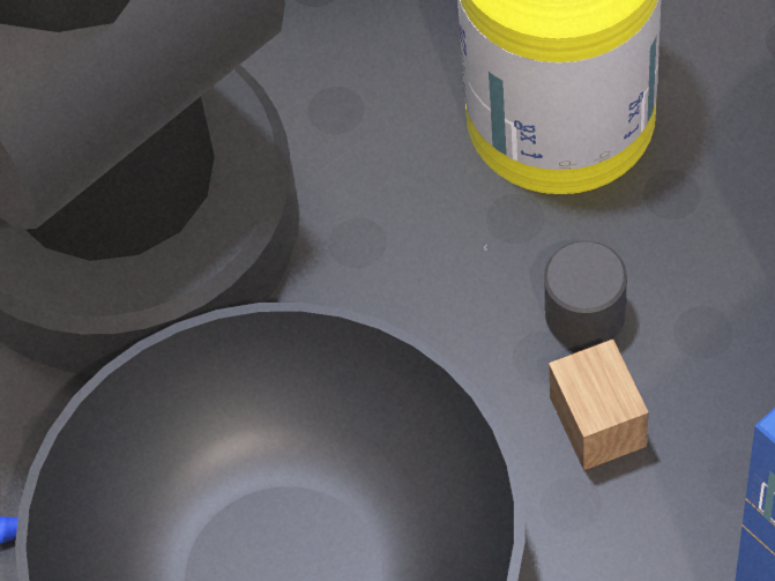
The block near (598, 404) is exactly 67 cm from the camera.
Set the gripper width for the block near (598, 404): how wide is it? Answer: about 2.1 cm
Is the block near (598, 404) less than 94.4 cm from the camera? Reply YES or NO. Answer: YES
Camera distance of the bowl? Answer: about 67.3 cm
